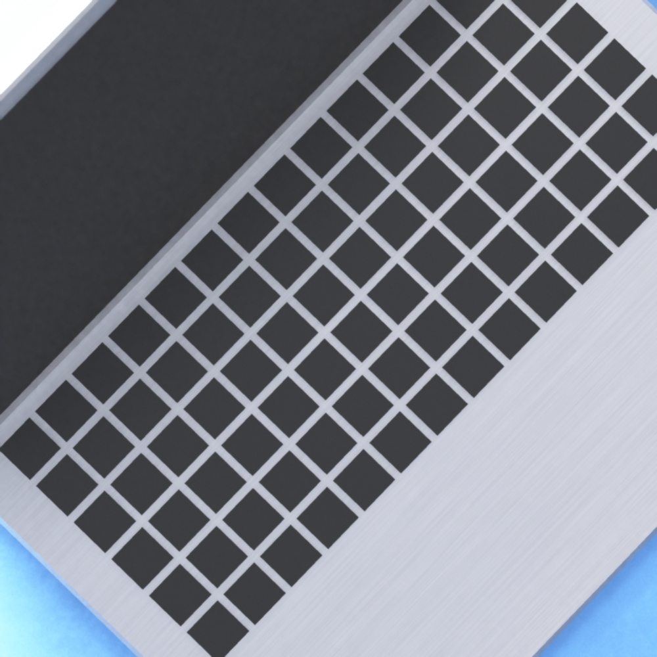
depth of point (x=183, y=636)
660mm
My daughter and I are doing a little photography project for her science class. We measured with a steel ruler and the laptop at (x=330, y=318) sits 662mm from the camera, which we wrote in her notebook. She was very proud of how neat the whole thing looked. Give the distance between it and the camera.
662mm
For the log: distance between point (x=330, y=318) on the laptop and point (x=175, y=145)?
100mm
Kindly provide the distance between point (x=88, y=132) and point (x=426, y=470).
195mm
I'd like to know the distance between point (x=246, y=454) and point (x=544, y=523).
111mm
